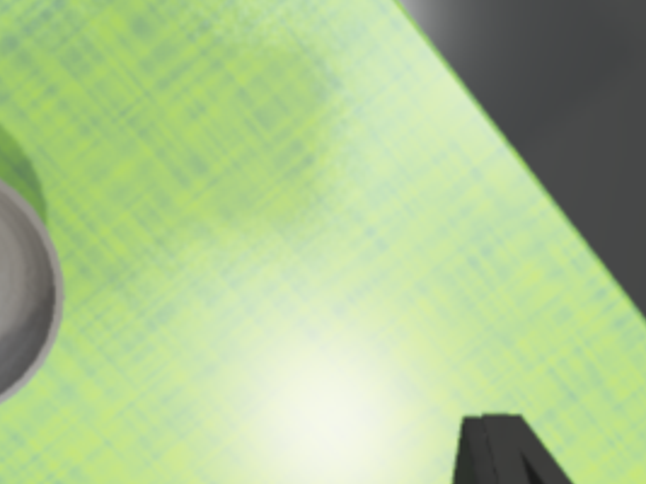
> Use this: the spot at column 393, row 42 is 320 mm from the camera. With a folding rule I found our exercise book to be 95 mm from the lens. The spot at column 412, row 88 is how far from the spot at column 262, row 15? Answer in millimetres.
The spot at column 262, row 15 and the spot at column 412, row 88 are 60 mm apart.
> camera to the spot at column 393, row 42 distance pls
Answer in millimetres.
The camera is separated from the spot at column 393, row 42 by 320 mm.
